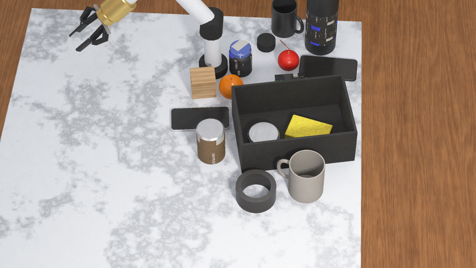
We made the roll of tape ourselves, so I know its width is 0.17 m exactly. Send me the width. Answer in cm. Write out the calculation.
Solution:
Physical size ≈ 17.0 cm (from the question)
No estimate is needed, so the answer is 17.0 cm.
